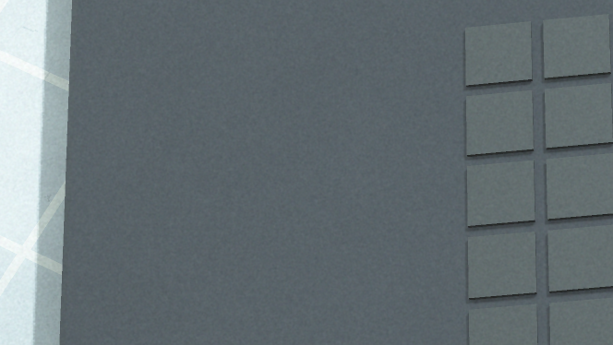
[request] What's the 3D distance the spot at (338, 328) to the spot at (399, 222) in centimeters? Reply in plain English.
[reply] Straight line: 3 cm.
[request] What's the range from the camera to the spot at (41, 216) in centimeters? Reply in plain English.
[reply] The camera is 102.3 cm from the spot at (41, 216).
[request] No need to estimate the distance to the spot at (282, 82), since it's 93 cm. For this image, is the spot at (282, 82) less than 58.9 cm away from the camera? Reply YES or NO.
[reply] NO.
